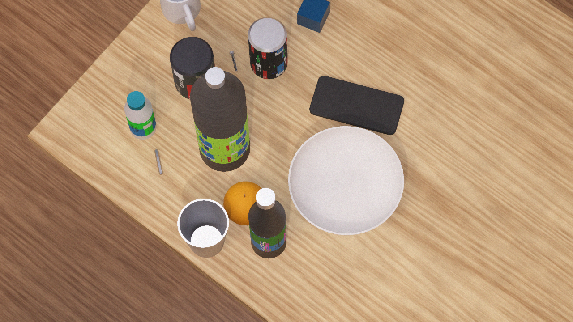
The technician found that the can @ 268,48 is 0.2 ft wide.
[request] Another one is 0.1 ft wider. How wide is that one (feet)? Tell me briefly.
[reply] That comes to 0.3 ft.
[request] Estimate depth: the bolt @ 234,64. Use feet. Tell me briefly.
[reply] It's 8.4 ft away.
